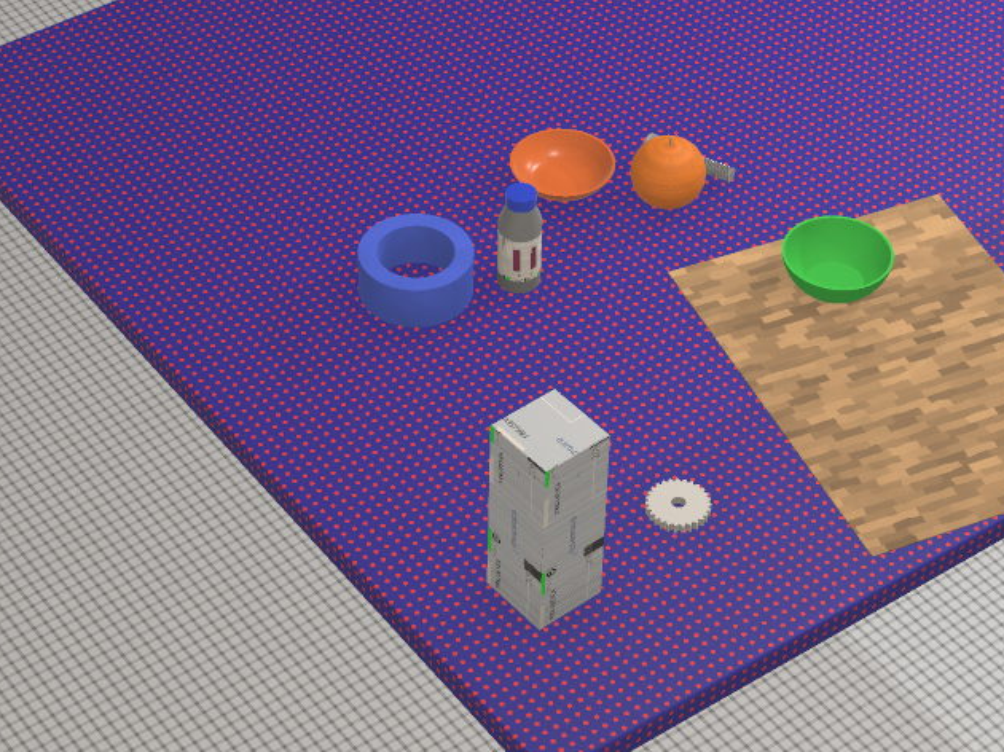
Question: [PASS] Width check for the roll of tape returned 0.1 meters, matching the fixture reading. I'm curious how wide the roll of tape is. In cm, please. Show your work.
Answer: Physical size ≈ 10.0 cm, as given
There's nothing to calculate: the width is 10.0 cm.
